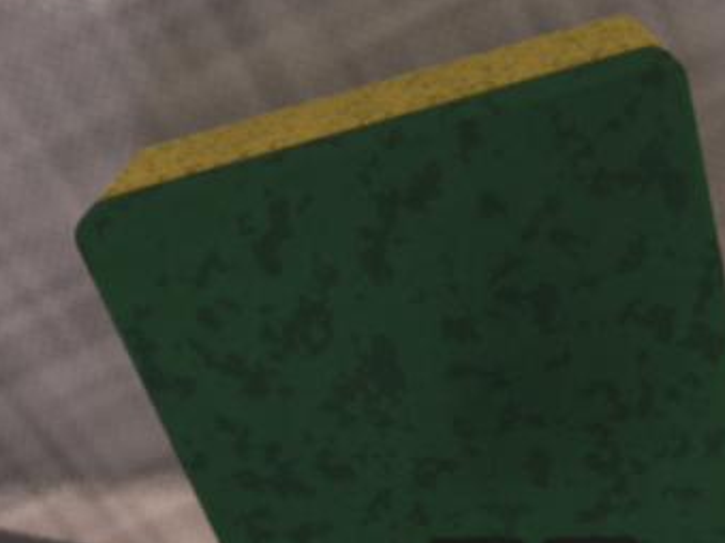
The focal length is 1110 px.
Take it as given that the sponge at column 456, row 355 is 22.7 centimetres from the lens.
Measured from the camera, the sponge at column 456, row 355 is 22.7 centimetres away.
